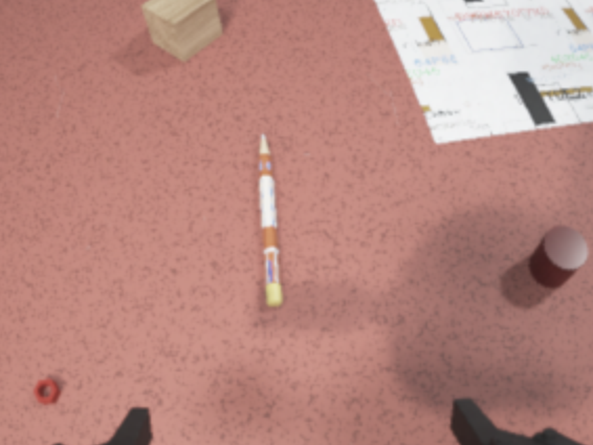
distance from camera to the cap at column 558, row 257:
25.9cm.
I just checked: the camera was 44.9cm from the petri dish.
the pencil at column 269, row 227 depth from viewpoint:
29.9cm.
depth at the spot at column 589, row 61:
36.6cm.
